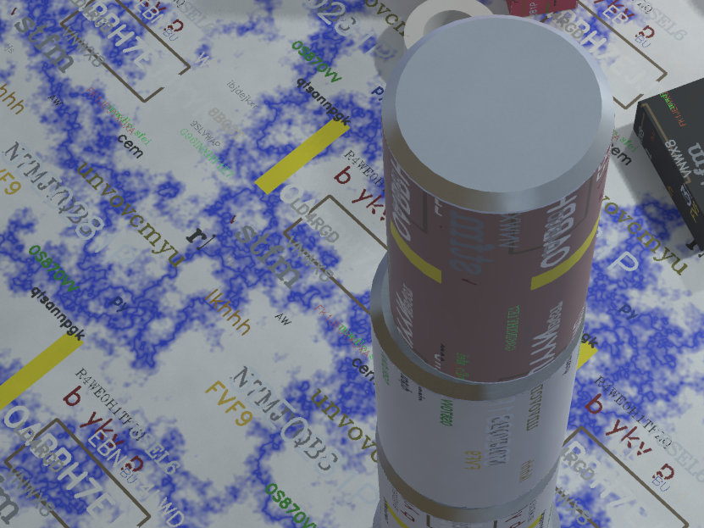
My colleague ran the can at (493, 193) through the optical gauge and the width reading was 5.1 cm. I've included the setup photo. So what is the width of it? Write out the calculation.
Real size = 5.1 cm (your figure)
Answer: 5.1 cm
